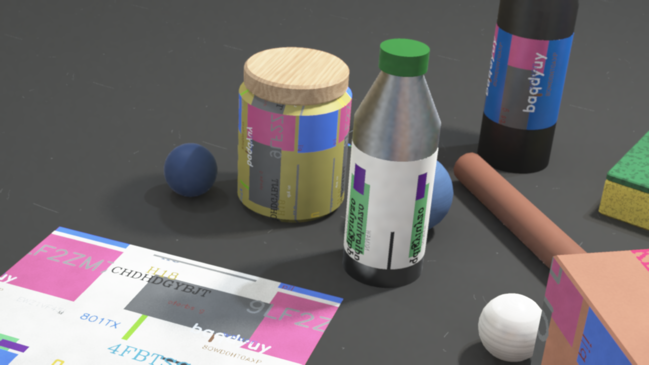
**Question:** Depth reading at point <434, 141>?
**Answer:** About 597 millimeters from the camera.

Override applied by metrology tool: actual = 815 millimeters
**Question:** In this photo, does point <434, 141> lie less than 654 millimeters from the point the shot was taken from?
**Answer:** no

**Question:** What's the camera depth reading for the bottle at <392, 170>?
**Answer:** The depth is 809 millimeters.

